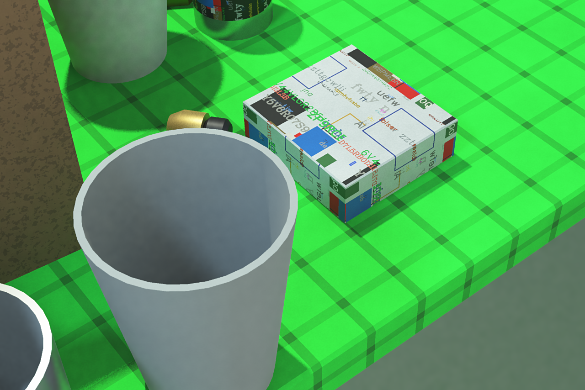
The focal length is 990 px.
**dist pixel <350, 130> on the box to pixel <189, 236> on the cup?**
122 mm

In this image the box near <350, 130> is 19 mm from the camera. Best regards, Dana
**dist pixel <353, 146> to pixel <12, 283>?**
183 mm

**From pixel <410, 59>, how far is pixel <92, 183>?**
273 mm

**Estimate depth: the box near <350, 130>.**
That 19 mm doesn't fit this picture. I'd estimate 517 mm.

